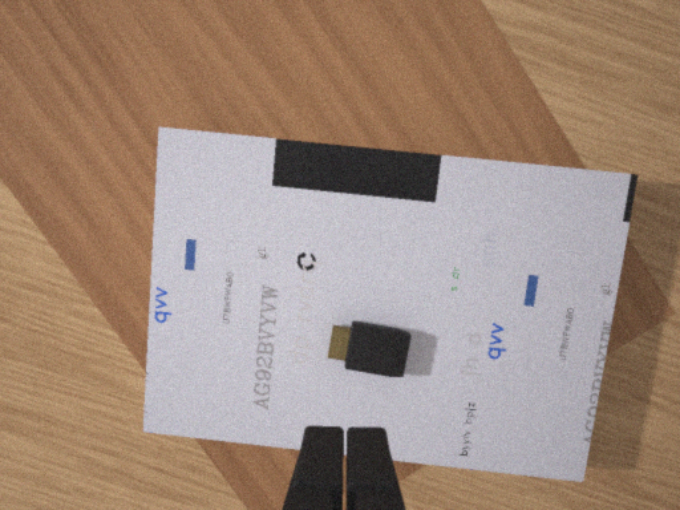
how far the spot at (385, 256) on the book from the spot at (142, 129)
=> 140 mm
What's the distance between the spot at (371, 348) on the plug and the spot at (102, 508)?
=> 187 mm
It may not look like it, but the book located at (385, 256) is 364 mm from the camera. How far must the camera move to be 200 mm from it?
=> 164 mm
